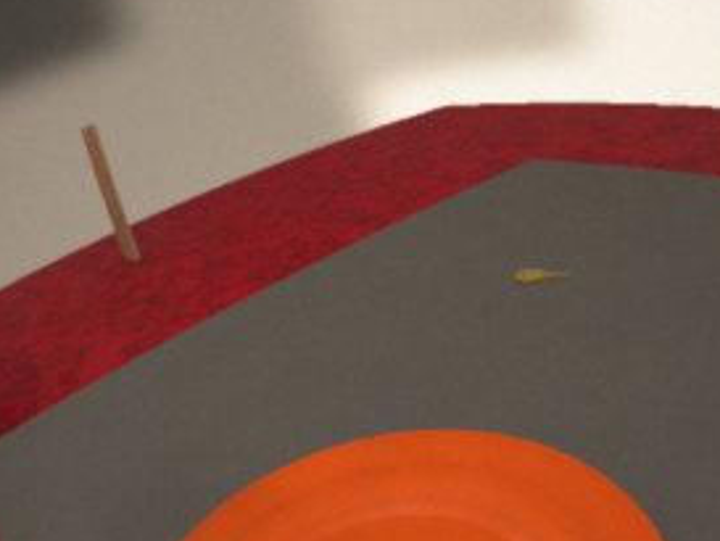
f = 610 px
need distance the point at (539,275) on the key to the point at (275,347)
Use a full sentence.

The segment joining the point at (539,275) on the key and the point at (275,347) has a length of 0.213 metres.

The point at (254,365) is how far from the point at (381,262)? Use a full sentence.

The direct distance between the point at (381,262) and the point at (254,365) works out to 0.182 metres.

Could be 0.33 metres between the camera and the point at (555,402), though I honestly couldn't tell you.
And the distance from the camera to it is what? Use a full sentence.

The point at (555,402) is at a depth of 0.319 metres.

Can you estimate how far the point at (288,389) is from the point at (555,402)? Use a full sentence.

Going straight from the point at (555,402) to the point at (288,389) covers 0.177 metres.

